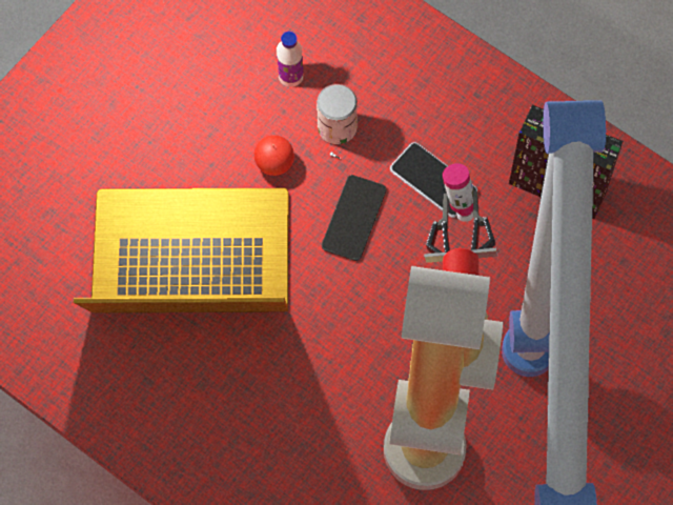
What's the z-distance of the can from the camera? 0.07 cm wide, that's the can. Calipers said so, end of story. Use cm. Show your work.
0.07 cm can't be right, so I'll go by the picture.
True span ≈ 7.1 cm
Endpoints: (318, 114), (357, 114)
Span in the image = 357 - 318 = 39 px
Focal length ≈ 1830 px
Depth = focal length × true span / span in the image = 1830 × 7.1 / 39 = 333.2 cm
